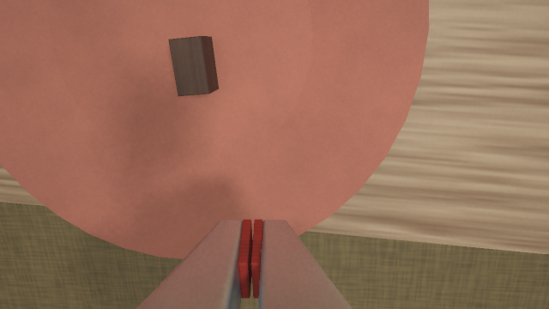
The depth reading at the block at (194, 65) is 185 mm.
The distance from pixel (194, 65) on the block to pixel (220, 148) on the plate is 56 mm.
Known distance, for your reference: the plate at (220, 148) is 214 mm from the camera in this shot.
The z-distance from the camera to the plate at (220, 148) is 214 mm.
